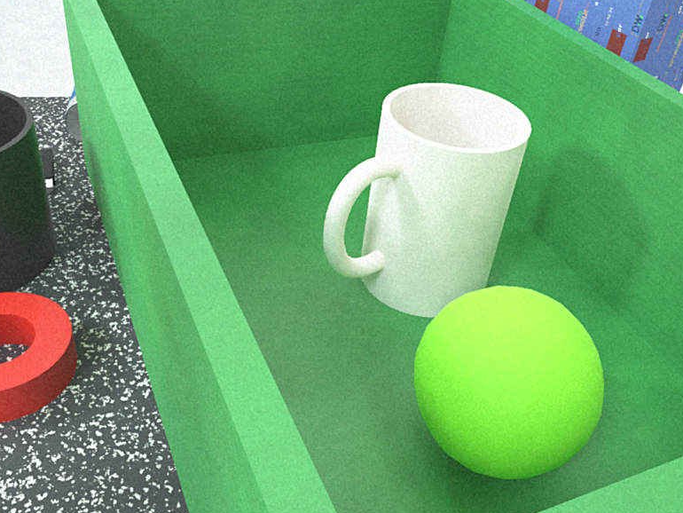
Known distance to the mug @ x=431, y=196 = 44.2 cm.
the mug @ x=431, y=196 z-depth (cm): 44.2
